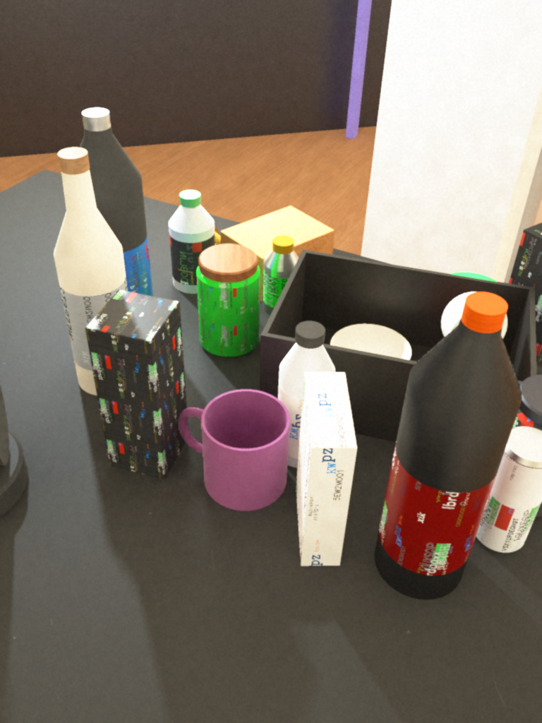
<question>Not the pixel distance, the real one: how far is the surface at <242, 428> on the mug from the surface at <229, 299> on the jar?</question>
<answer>Around 0.179 metres, point to point.</answer>
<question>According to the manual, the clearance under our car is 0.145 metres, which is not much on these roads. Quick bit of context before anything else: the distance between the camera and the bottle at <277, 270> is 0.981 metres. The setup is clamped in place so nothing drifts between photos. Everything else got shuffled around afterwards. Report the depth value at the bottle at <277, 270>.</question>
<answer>That's given as 0.981 metres.</answer>
